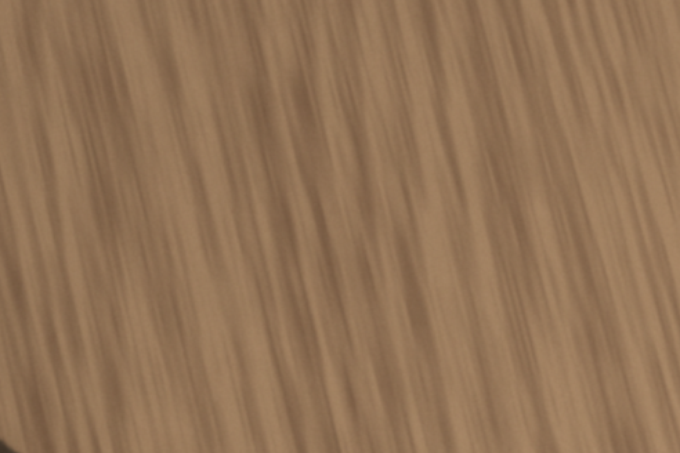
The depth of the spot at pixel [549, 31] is 46 centimetres.
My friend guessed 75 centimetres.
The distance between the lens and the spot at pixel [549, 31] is 46 centimetres.
